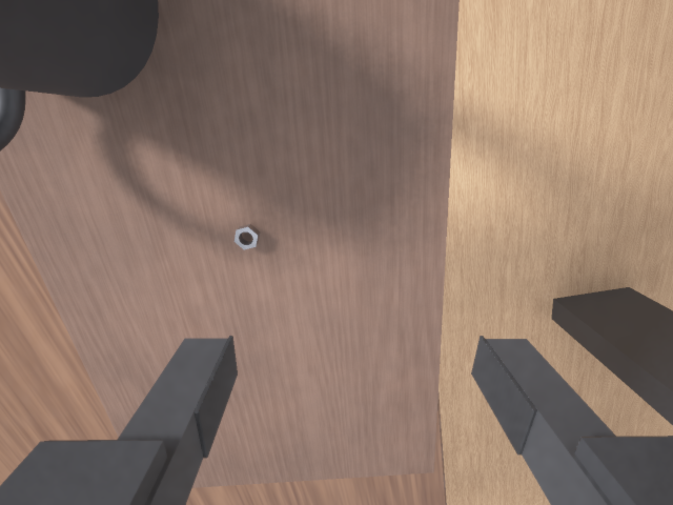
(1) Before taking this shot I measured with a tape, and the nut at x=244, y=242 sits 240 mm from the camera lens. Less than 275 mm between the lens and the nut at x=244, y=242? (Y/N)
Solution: Y
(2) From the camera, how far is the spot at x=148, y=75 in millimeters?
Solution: 202 mm
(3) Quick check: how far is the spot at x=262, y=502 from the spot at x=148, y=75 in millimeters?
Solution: 436 mm
